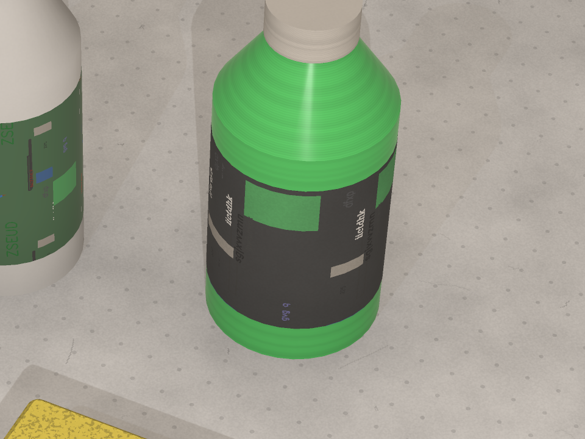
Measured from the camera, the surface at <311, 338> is 795 millimeters away.
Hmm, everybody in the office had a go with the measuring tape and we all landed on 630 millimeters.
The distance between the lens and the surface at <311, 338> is 630 millimeters.
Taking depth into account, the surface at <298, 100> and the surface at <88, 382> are 100 millimeters apart.
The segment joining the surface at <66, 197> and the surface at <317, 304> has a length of 73 millimeters.
